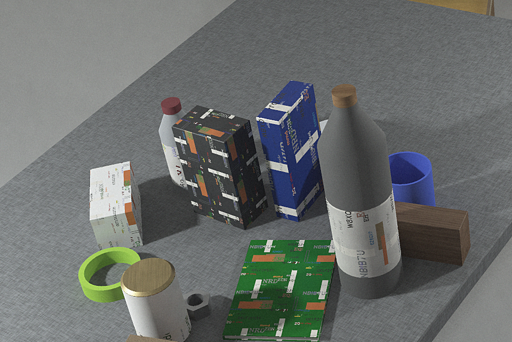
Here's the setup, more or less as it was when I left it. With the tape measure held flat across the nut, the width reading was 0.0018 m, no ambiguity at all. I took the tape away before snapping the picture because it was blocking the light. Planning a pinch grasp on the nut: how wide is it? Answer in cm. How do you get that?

0.0018 m can't be right, so I'll go by the picture.
Distance ≈ 154.8 cm
Edge pixels: (186, 308), (211, 300)
Span in pixels = √((211 − 186)² + (308 − 300)²) = 26 px
Focal length ≈ 1120 px
Real span = distance × span in pixels ÷ focal length = 154.8 × 26 ÷ 1120 = 3.6 cm
